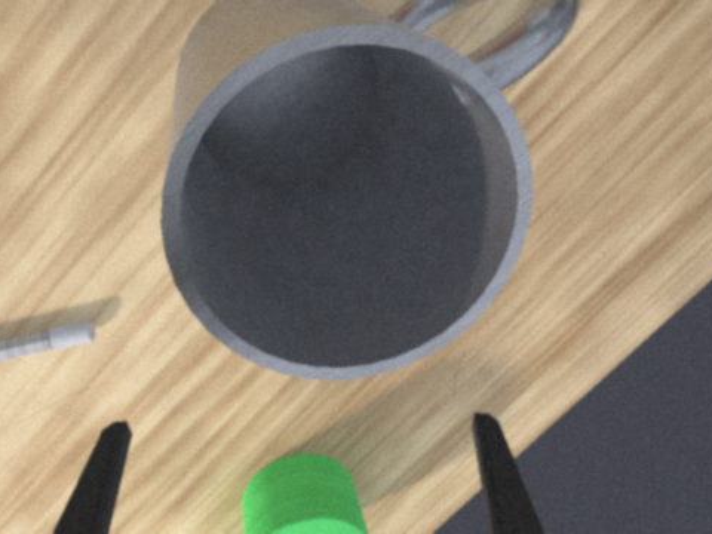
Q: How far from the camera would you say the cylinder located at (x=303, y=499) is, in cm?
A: around 26.8 cm
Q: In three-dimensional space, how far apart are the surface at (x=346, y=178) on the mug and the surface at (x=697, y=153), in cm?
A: around 14.4 cm
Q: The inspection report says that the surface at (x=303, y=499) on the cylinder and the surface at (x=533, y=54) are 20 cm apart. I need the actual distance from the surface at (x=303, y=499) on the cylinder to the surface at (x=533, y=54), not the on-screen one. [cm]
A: 20 cm
